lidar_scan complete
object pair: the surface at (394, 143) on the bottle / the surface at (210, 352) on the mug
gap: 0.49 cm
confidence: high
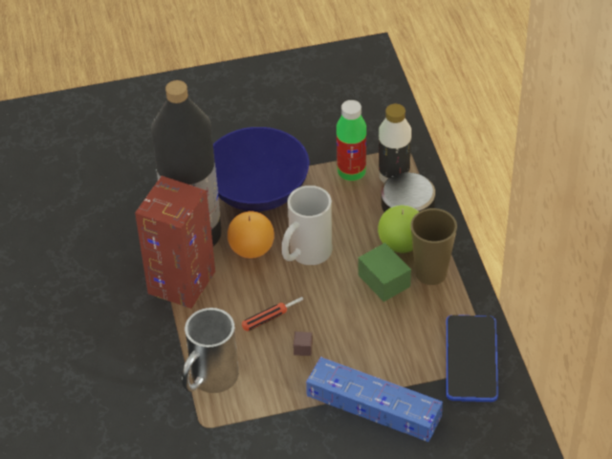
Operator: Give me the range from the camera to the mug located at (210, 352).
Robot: 2.18 m
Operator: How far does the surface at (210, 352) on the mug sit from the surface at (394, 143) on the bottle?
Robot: Roughly 0.49 m. The 0.49 cm figure must have the wrong number or unit.
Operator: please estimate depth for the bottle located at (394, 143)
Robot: 2.45 m
